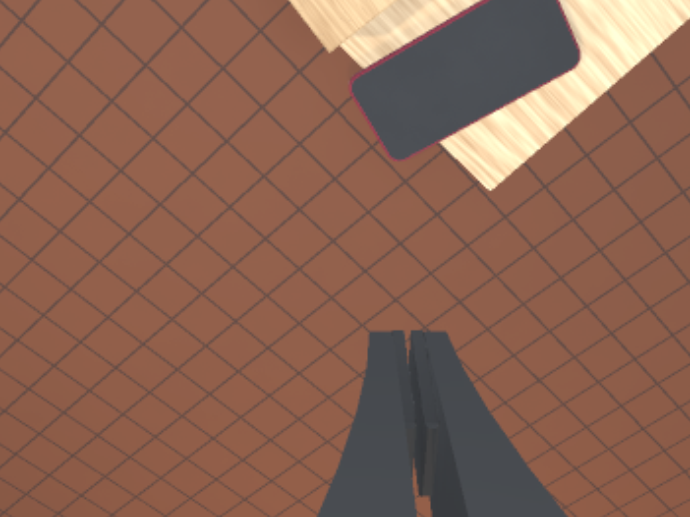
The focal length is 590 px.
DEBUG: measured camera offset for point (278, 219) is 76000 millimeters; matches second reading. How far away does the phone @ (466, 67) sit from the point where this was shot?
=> 406 millimeters.
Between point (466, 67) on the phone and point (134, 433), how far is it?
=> 461 millimeters.
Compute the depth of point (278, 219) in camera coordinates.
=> About 480 millimeters, going by the photo. Is 76000 millimeters a typo?
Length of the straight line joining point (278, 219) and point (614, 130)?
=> 270 millimeters.
